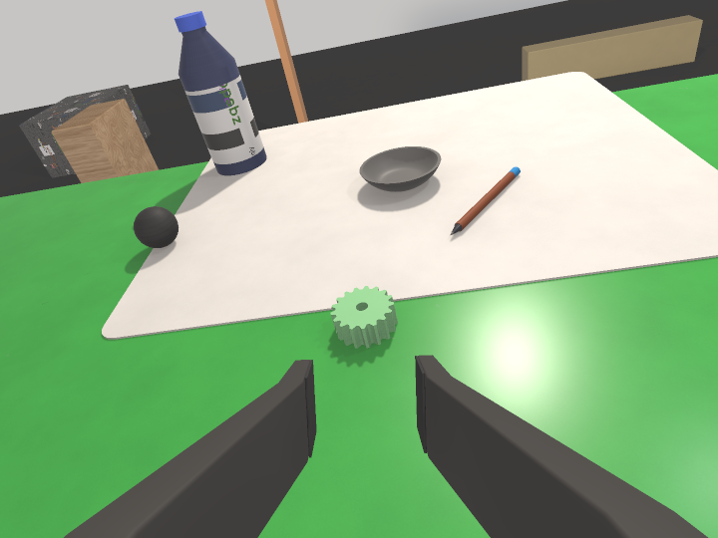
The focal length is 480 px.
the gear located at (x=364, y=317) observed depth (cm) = 30.6
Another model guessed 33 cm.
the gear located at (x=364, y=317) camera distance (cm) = 30.6
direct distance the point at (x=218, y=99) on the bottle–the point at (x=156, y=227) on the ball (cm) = 17.4
